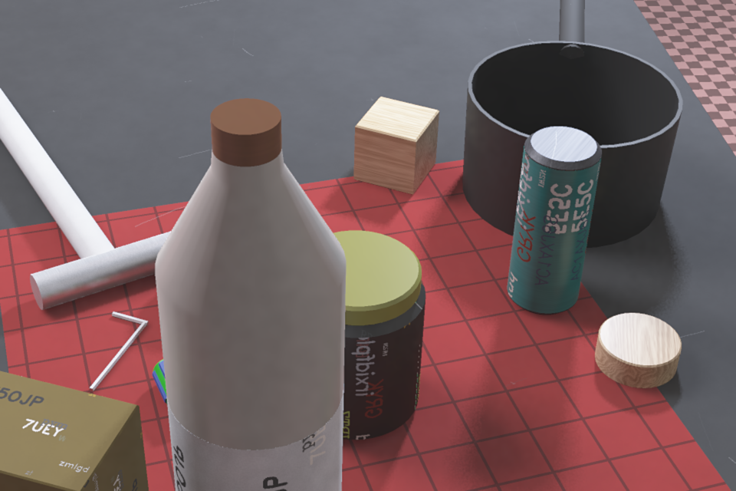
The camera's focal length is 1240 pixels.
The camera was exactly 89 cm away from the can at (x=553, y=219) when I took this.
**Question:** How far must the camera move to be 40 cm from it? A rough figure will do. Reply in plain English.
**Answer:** It works out to 49 cm.

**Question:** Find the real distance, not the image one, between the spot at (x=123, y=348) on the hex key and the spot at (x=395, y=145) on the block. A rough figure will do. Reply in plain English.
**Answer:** 30 cm

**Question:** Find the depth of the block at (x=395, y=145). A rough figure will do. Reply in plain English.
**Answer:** Depth: 105 cm.

